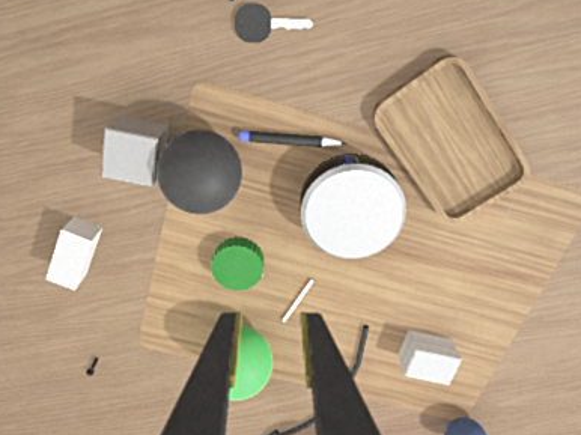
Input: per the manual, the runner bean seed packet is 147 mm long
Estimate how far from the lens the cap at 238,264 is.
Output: Roughly 442 mm
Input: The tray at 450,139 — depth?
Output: Roughly 408 mm
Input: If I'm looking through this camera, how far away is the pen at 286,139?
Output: Roughly 401 mm
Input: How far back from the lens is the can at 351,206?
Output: Roughly 399 mm
